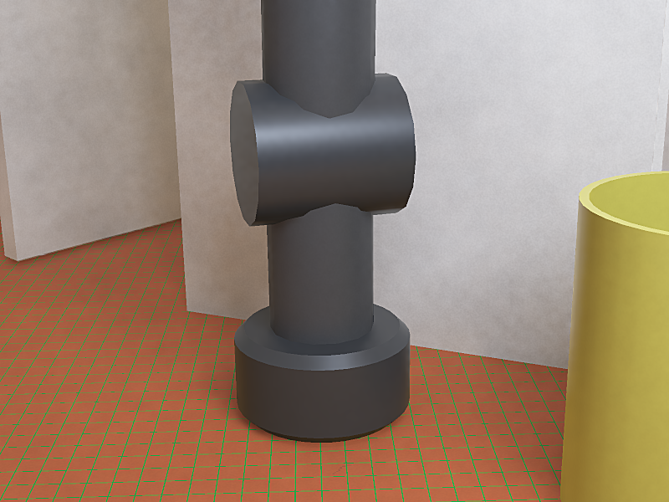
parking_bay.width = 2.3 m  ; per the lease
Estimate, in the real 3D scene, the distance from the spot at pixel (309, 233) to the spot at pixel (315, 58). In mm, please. Close to 62 mm.
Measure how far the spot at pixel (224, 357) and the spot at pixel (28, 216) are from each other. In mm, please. About 190 mm, straight-line.
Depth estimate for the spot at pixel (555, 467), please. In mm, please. About 353 mm.
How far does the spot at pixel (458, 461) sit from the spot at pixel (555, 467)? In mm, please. Just about 34 mm.
